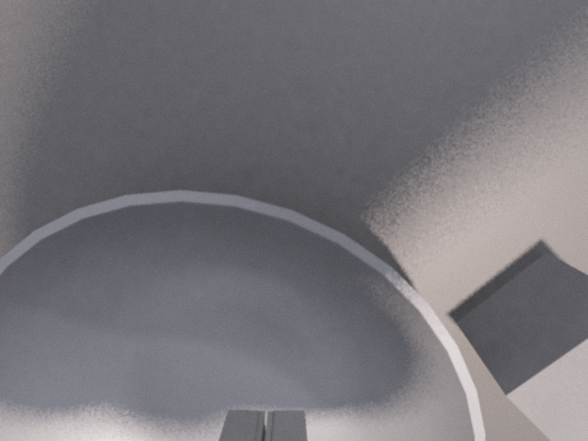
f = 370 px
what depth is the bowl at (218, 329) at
approx. 14.8 centimeters
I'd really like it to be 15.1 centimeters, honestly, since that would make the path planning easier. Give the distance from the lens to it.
approx. 14.8 centimeters
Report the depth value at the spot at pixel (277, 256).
approx. 12.7 centimeters
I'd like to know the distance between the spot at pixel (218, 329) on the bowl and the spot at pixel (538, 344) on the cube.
approx. 10.9 centimeters
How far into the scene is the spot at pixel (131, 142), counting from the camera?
approx. 13.8 centimeters
